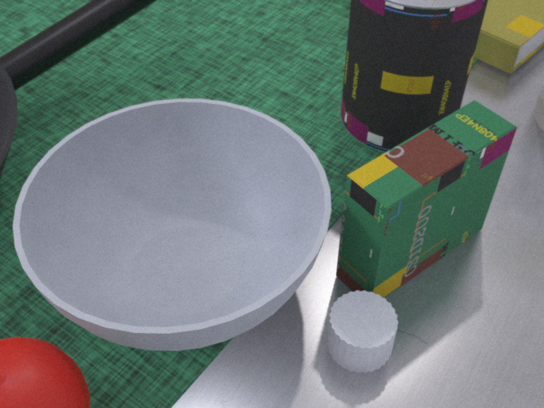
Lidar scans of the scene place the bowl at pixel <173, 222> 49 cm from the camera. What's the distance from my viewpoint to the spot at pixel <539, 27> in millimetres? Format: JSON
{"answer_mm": 617}
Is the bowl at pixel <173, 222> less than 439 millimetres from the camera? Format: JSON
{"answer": false}
